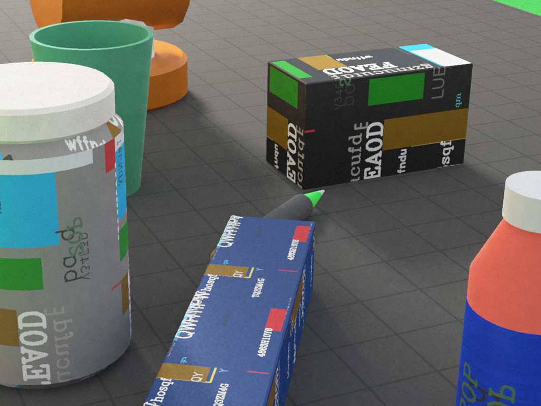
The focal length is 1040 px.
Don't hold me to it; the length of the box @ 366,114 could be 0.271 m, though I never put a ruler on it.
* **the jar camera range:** 0.435 m
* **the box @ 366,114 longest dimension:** 0.142 m
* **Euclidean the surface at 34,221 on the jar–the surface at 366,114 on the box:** 0.317 m
